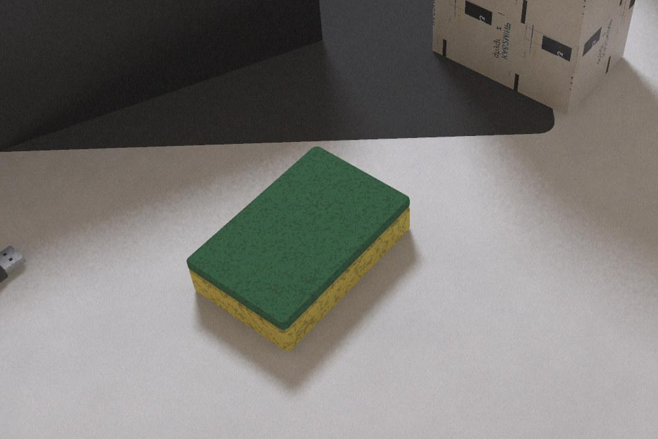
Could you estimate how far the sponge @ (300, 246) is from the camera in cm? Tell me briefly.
Seen from the camera, the sponge @ (300, 246) lies at a depth of 49 centimeters.
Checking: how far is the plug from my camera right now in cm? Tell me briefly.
The camera is separated from the plug by 50.7 centimeters.
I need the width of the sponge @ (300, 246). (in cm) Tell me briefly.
The width across the sponge @ (300, 246) works out to 7 centimeters.
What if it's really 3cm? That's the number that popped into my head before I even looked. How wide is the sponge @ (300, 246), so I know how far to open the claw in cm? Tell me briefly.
The width of the sponge @ (300, 246) is 7 centimeters.
